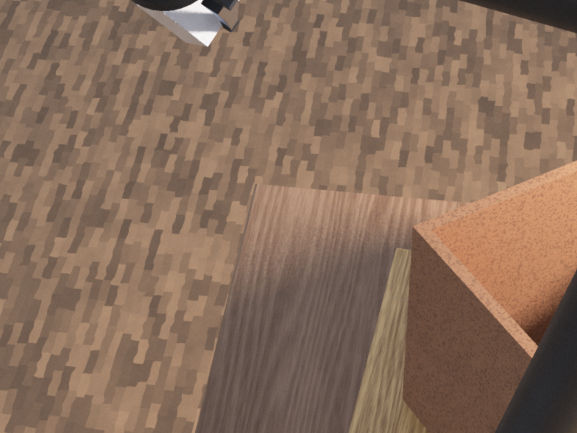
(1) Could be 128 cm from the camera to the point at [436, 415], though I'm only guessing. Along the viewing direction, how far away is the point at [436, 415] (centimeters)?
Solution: 105
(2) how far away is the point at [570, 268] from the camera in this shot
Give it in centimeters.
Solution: 108.5
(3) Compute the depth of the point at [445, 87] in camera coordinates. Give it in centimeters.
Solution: 243.8
